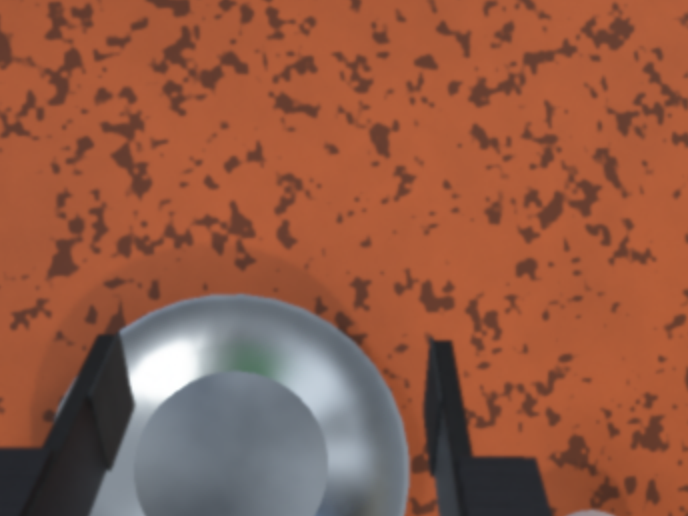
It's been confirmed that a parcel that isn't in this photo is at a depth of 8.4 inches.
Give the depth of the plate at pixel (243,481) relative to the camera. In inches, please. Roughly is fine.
11
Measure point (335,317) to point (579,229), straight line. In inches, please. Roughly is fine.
5
